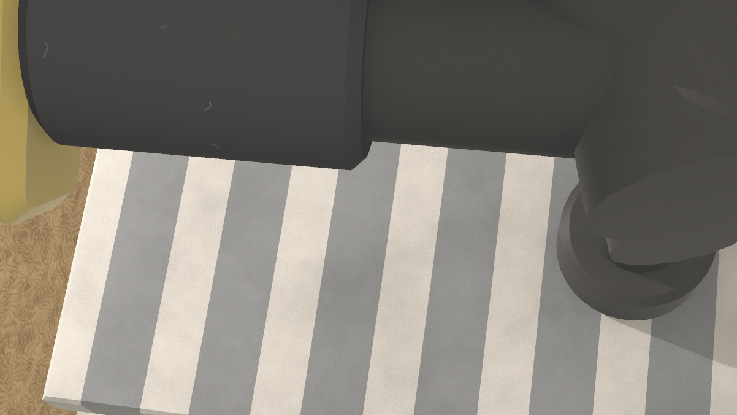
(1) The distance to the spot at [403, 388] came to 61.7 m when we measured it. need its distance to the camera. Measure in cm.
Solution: It looks closer to 61.7 centimetres, so I'd double-check that 61.7 m.
